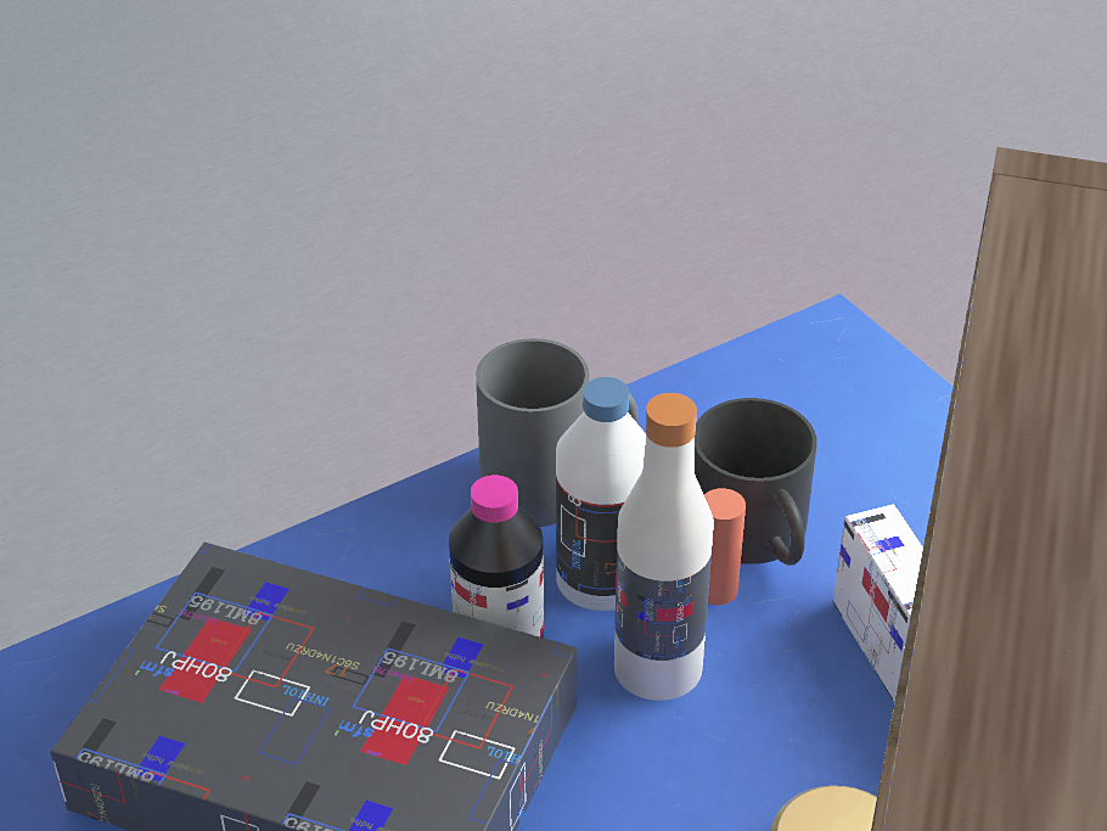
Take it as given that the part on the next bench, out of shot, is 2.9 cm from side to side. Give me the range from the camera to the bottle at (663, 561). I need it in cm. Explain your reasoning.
True span ≈ 5.8 cm
Edges: (617, 544), (710, 549)
Span in pixels = √((710 − 617)² + (549 − 544)²) = 93 px
Focal length ≈ 1890 px
Depth = focal length × true span ÷ span in pixels = 1890 × 5.8 ÷ 93 = 117.9 cm
